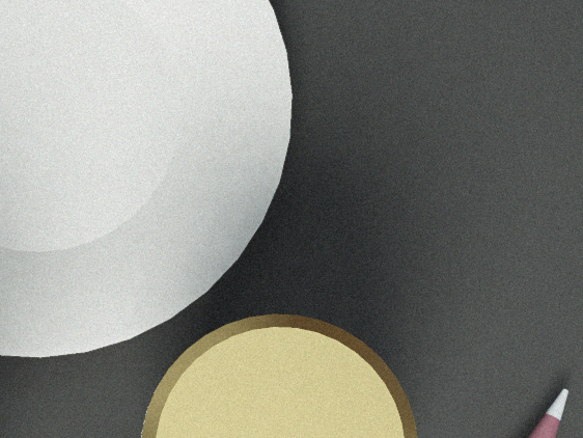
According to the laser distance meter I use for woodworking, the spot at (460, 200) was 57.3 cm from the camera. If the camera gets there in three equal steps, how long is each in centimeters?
19.1 cm

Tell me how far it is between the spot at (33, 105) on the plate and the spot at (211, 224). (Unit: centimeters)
5.8 cm

